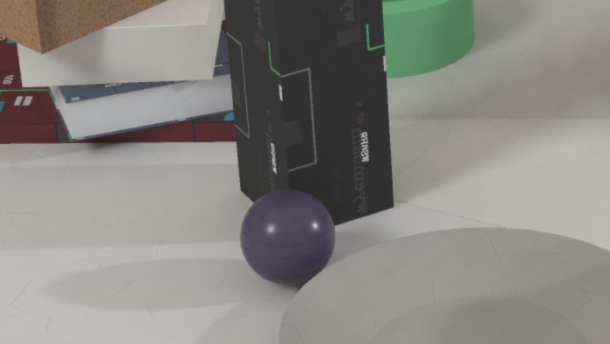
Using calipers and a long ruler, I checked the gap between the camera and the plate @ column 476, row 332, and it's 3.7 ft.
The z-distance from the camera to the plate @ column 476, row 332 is 3.7 ft.
